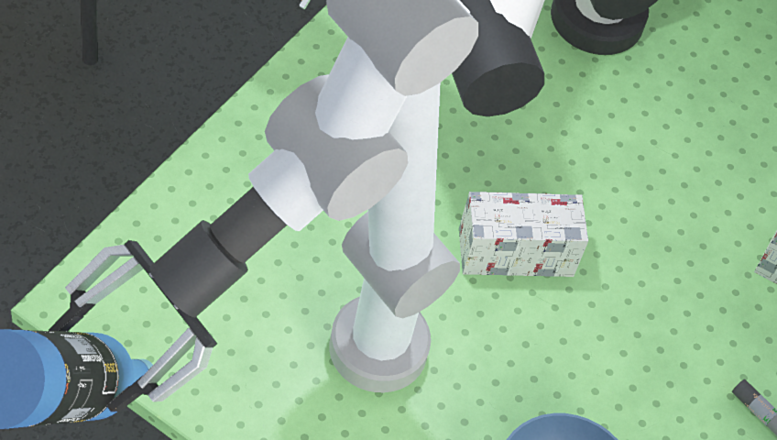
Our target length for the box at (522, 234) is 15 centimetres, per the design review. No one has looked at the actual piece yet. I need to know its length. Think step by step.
Depth ≈ 190.3 cm
Edge pixels: (459, 232), (586, 235)
Size in the image = sqrt((586 - 459)^2 + (235 - 232)^2) = 127 px
Focal length ≈ 1690 px
Physical size = depth * size in the image / focal length = 190.3 * 127 / 1690 = 14.3 cm
